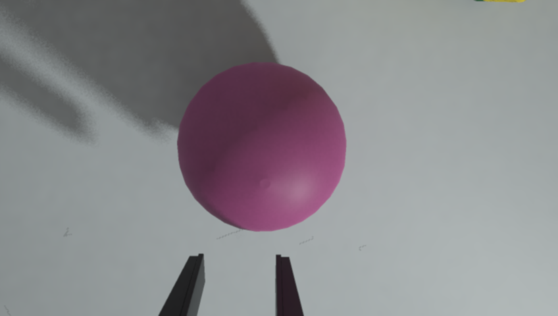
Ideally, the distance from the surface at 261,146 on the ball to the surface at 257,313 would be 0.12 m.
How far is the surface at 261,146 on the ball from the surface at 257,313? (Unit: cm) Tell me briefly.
Looks like 12.4 centimetres.

